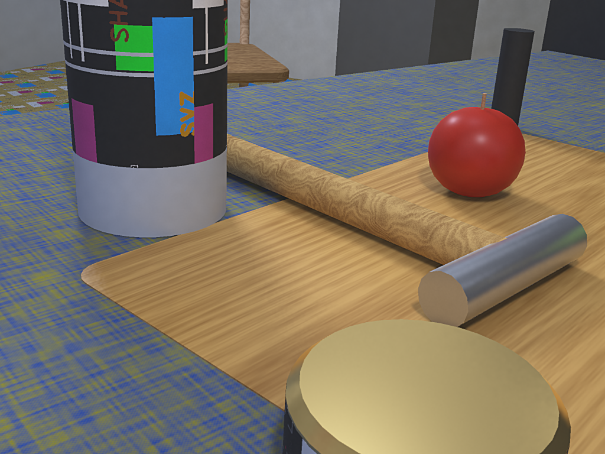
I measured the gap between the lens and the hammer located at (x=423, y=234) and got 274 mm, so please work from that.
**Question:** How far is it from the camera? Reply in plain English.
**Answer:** Measured from the camera, the hammer located at (x=423, y=234) is 274 mm away.

